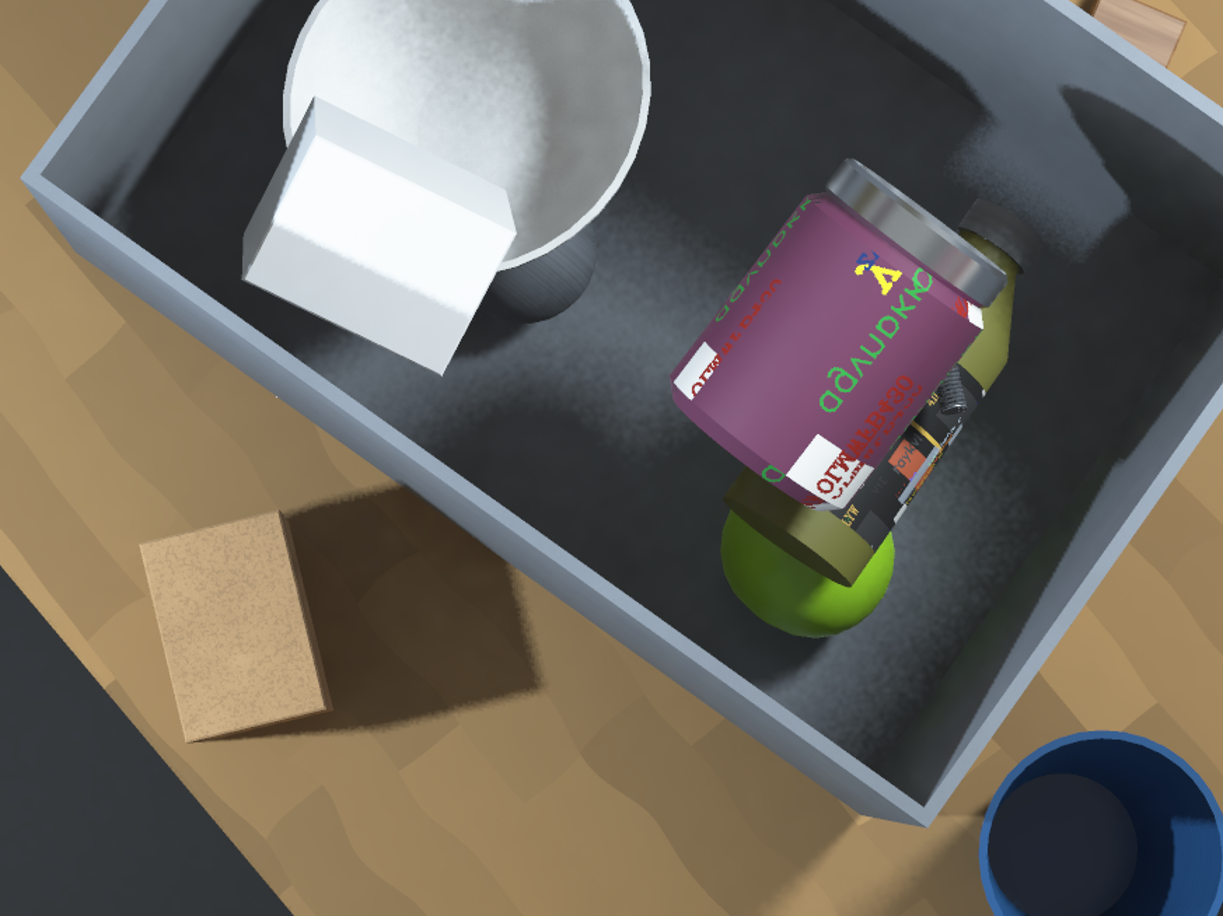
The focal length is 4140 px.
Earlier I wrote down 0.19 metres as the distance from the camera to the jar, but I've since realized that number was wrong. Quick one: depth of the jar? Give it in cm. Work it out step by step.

Real size ≈ 10.7 cm
Edge pixels: (741, 461), (931, 215)
Size in the image = √((931 − 741)² + (461 − 215)²) = 311 px
Depth = focal length × real size / size in the image = 4140 × 10.7 / 311 = 142.4 cm
